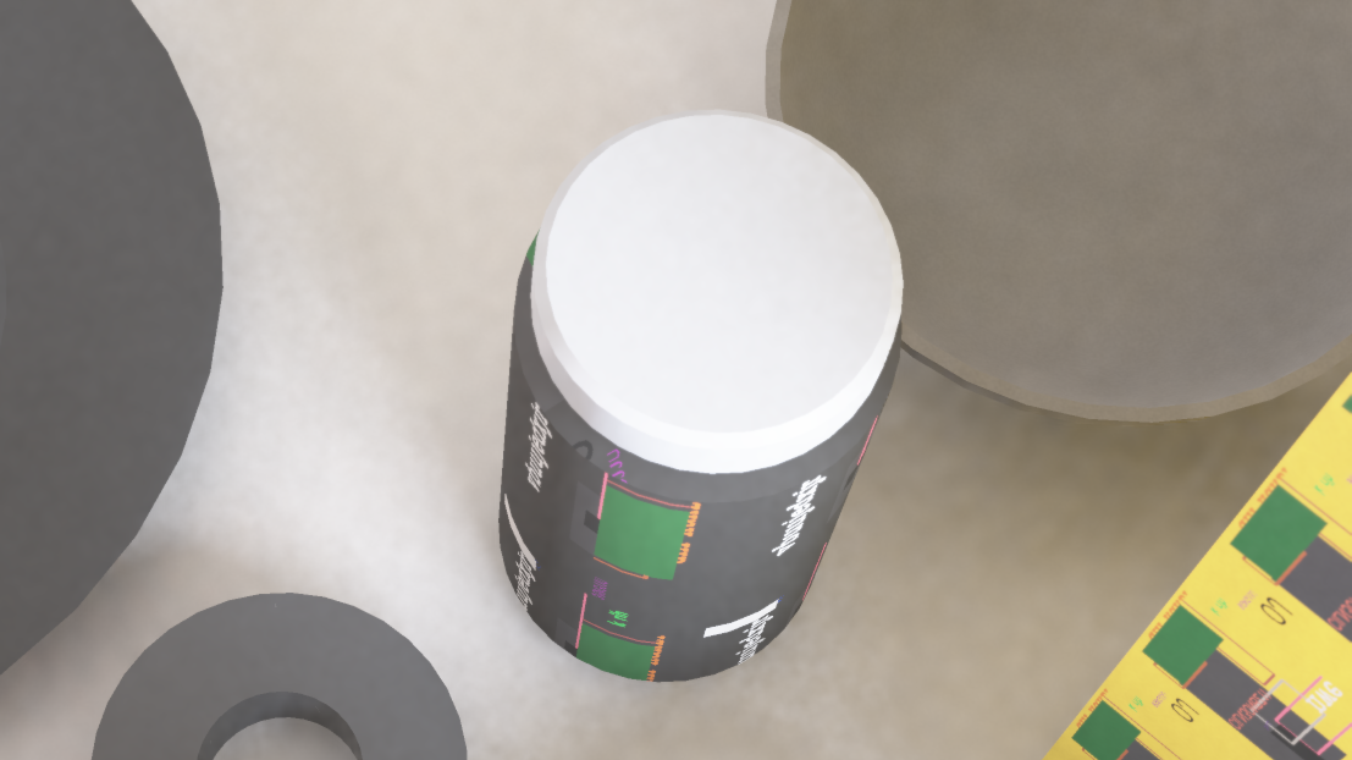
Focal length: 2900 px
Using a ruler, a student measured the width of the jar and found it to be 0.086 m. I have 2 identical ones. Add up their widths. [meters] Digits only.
0.172

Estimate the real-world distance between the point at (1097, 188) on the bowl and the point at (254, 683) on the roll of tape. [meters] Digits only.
0.285

